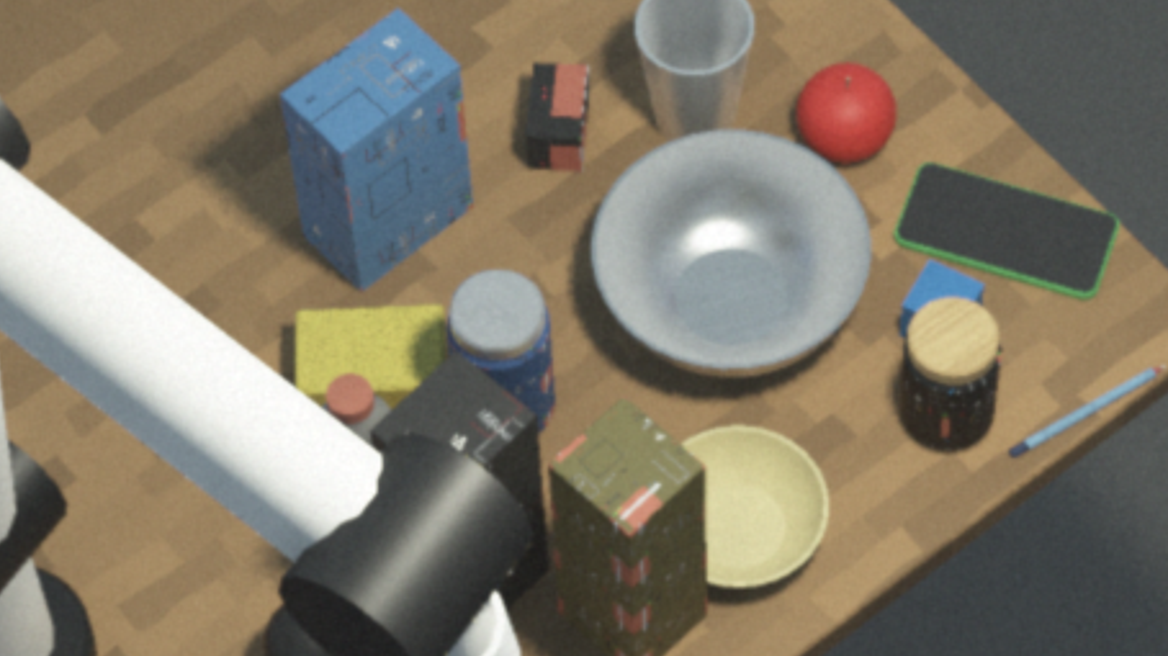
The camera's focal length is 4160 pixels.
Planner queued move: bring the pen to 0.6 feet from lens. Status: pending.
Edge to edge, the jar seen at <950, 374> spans 0.2 feet.
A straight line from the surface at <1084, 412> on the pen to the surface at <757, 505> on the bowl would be 0.8 feet long.
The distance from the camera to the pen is 9.1 feet.
